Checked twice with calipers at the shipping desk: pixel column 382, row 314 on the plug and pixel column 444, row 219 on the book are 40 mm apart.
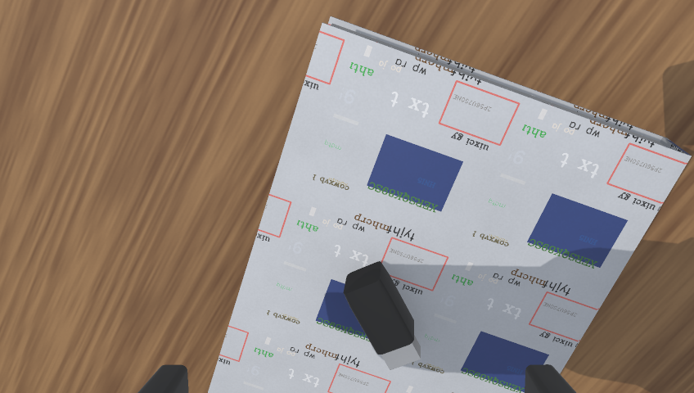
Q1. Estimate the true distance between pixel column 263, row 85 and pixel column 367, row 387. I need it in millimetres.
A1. I get 127 mm.

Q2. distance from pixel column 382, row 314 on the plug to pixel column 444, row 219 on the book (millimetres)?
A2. 40 mm

